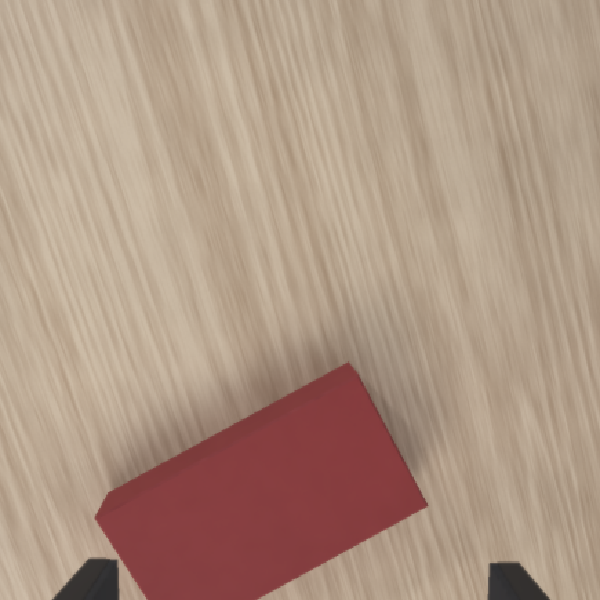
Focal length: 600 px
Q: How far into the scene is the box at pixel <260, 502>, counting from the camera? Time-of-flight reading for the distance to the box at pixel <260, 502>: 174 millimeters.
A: 174 millimeters
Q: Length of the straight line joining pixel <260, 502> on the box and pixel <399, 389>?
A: 57 millimeters
